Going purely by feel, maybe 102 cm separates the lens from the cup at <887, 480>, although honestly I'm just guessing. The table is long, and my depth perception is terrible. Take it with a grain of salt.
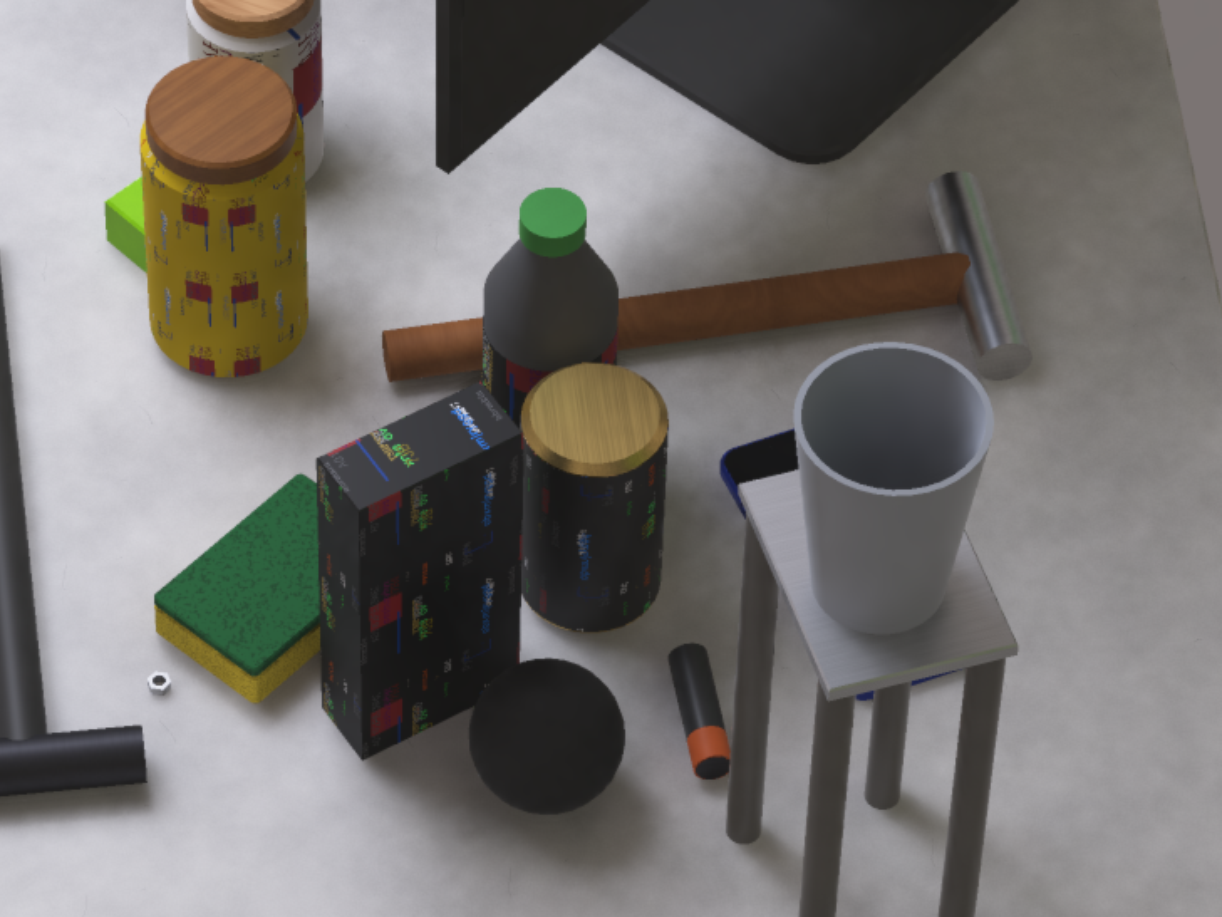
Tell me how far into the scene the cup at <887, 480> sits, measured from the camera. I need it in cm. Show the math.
Physical size ≈ 11.9 cm
Edge pixels: (886, 343), (914, 625)
Apparent size = sqrt((914 - 886)^2 + (625 - 343)^2) = 283 px
Focal length ≈ 6240 px
Distance from the camera = focal length * physical size / apparent size = 6240 * 11.9 / 283 = 262.4 cm
